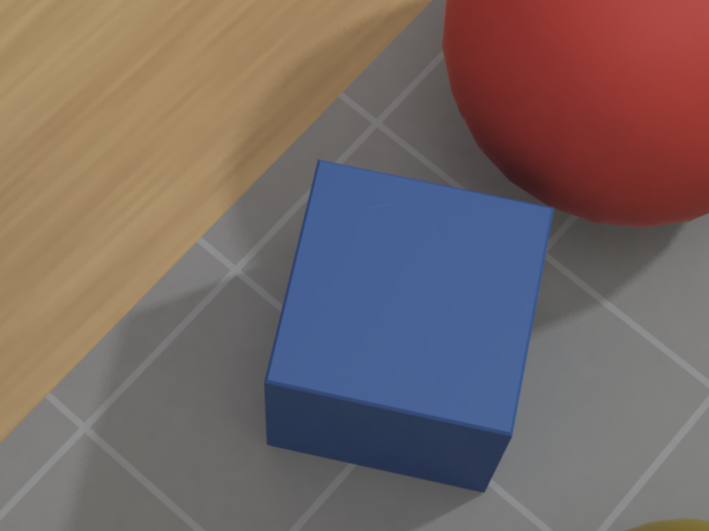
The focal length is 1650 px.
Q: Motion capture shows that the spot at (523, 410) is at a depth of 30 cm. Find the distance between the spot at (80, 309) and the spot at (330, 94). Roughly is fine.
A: around 6 cm
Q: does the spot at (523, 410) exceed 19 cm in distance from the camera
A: yes
